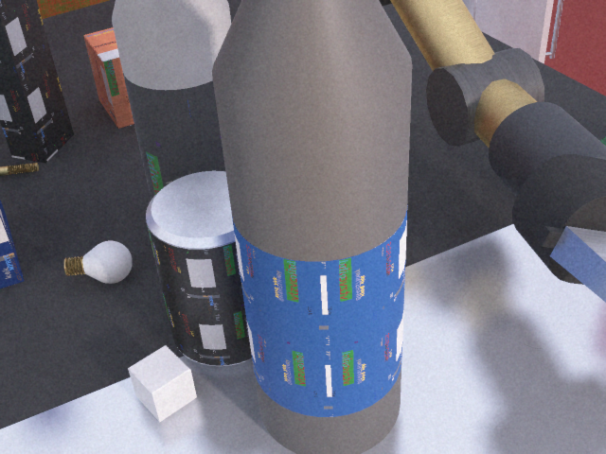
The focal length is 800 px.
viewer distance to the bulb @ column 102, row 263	57 centimeters.
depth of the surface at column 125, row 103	75 centimeters.
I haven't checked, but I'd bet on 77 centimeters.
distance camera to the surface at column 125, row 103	75 centimeters.
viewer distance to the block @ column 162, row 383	48 centimeters.
